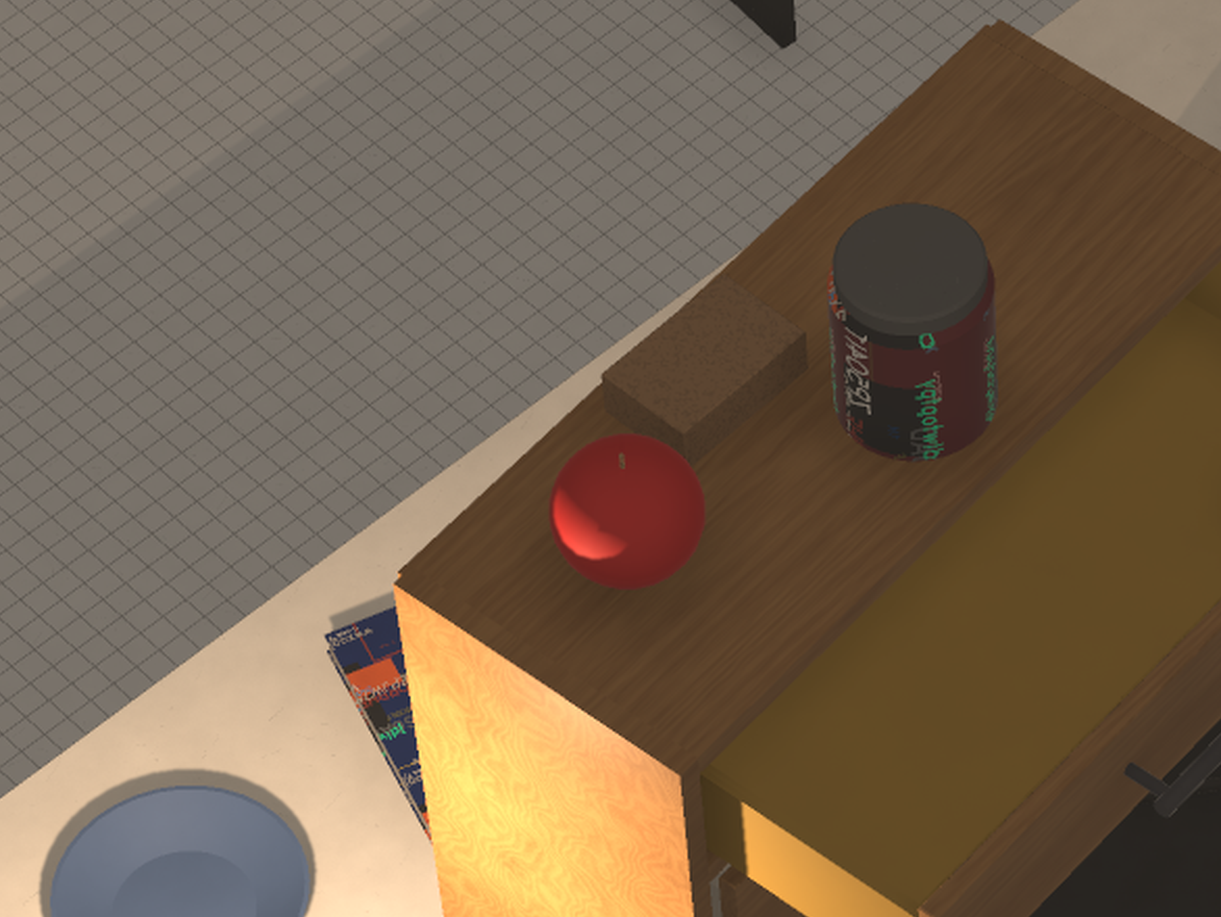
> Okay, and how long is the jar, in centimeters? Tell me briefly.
I'd say 14 cm.
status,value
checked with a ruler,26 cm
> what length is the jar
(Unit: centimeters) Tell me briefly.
26 cm.
